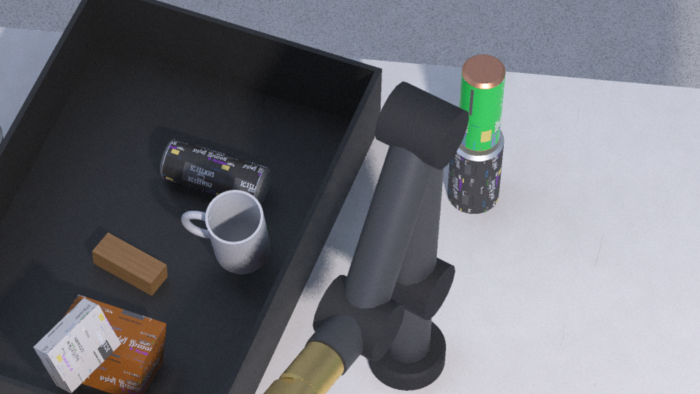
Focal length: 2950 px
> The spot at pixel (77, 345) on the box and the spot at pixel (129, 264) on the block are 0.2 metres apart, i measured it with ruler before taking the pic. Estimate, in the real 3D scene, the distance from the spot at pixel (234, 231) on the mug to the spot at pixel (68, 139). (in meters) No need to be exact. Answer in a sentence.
The vector from the spot at pixel (234, 231) on the mug to the spot at pixel (68, 139) has a length of 0.3 metres.
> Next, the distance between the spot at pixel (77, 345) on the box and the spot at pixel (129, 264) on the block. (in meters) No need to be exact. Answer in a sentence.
The straight-line distance between the spot at pixel (77, 345) on the box and the spot at pixel (129, 264) on the block is 0.2 metres.
